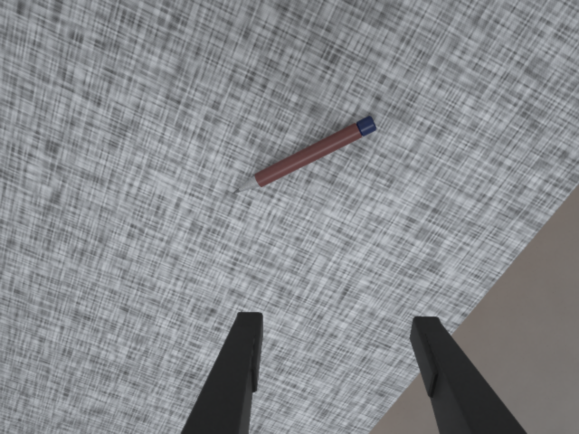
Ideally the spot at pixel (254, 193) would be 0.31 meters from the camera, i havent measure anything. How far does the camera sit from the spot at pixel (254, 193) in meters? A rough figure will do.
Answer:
0.27
